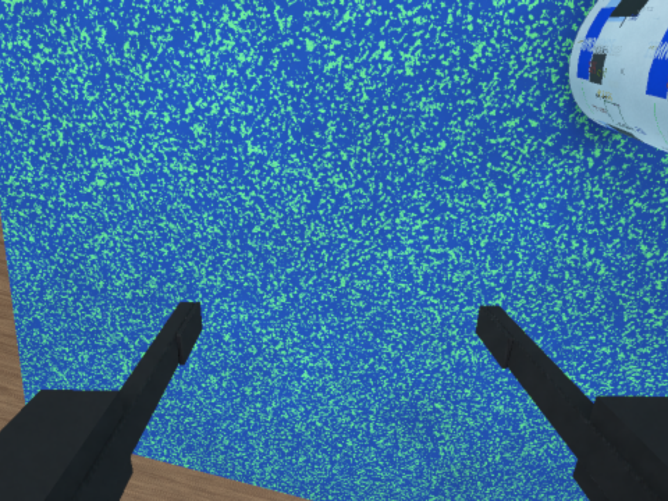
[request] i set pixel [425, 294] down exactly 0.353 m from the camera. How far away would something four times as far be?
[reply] 1.412 m
